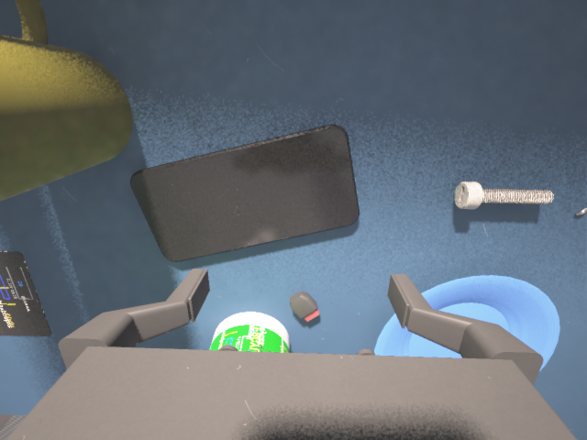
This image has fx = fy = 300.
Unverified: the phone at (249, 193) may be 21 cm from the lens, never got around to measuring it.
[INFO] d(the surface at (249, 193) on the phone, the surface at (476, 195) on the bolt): 15 cm
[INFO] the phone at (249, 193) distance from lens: 20 cm
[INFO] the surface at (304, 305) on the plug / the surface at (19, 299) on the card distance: 24 cm
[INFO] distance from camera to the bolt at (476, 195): 20 cm
